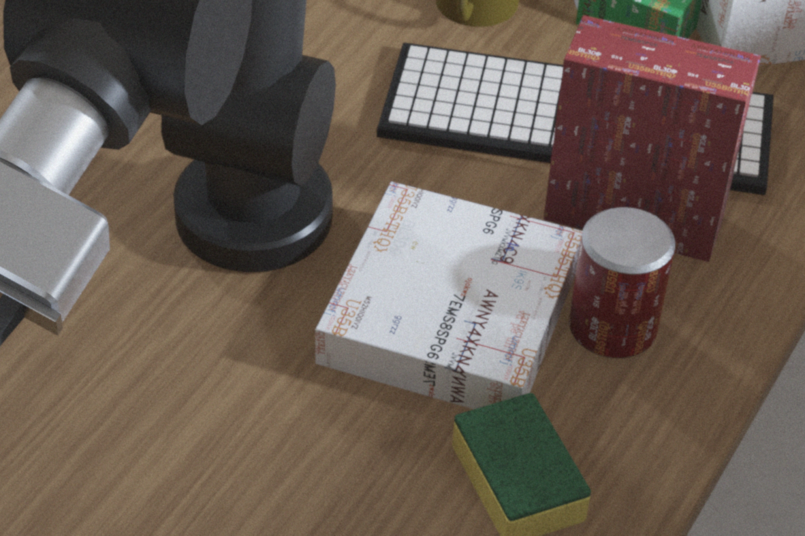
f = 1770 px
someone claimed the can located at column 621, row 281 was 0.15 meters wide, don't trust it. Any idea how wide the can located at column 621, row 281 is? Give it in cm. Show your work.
Depth ≈ 141.8 cm
Endpoints: (576, 274), (665, 291)
Apparent size = √((665 - 576)² + (291 - 274)²) = 91 px
True size = depth × apparent size / focal length = 141.8 × 91 / 1770 = 7.3 cm
